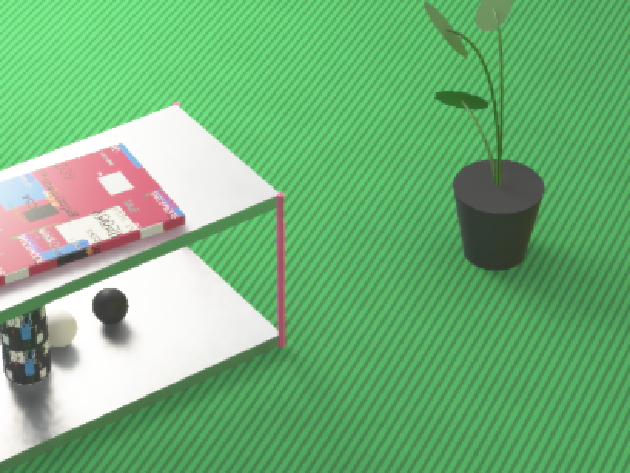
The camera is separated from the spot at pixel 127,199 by 2.4 m.
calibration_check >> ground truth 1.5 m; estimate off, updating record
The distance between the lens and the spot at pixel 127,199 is 1.5 m.
